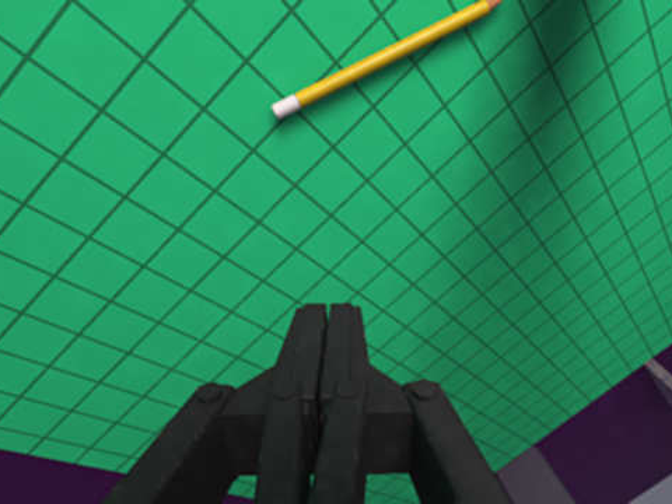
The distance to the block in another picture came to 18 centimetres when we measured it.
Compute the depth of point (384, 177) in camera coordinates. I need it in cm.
27.9 centimetres

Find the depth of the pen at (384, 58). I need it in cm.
22.9 centimetres

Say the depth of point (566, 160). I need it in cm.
31.2 centimetres

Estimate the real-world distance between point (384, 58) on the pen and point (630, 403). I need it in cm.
278.1 centimetres

